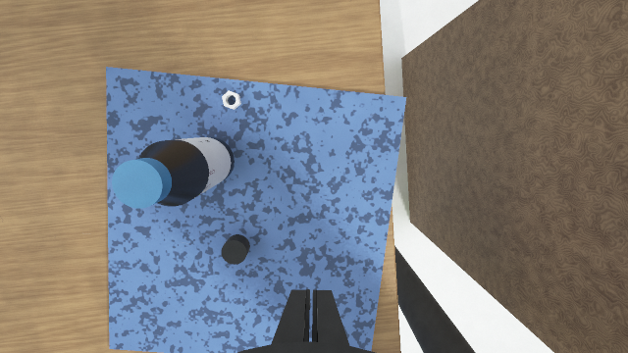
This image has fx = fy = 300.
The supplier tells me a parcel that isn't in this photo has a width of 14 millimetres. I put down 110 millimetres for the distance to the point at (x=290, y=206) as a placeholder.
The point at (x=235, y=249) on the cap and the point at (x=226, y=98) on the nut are 157 millimetres apart.
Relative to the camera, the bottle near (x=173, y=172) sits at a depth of 199 millimetres.
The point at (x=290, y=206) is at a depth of 330 millimetres.
